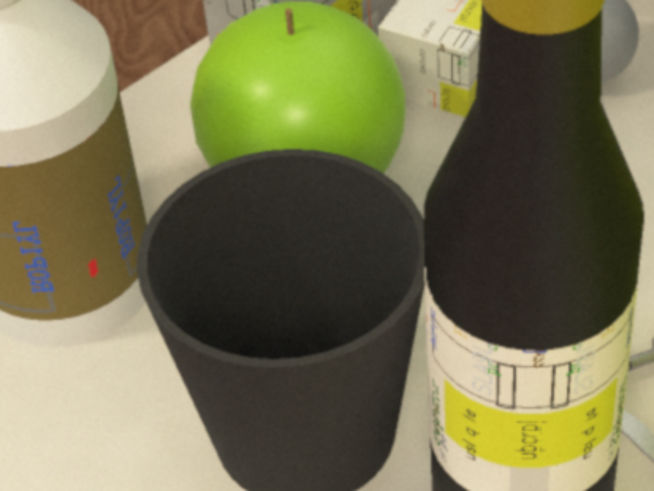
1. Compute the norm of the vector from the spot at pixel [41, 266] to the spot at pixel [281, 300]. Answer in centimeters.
8.1
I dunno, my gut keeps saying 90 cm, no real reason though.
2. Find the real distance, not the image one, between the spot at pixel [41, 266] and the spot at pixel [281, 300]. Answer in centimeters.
8.1
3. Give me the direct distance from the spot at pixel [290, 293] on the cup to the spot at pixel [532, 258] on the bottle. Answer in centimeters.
16.2
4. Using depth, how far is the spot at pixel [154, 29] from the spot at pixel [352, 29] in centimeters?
65.9
